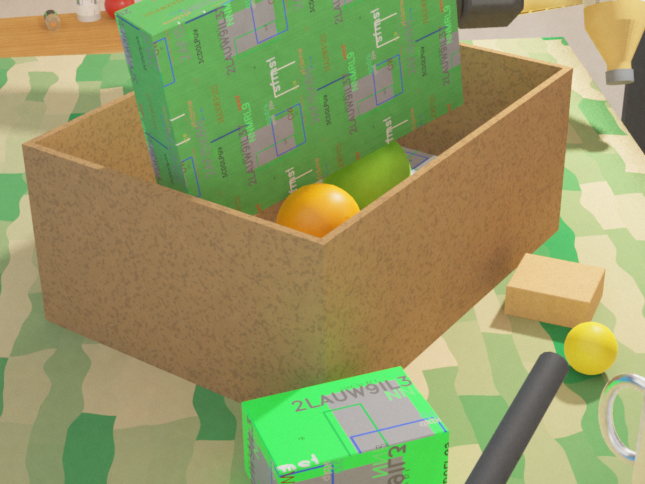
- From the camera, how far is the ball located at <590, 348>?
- Somewhere near 102.6 cm.
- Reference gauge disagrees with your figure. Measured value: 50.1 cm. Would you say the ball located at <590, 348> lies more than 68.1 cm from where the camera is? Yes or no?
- No
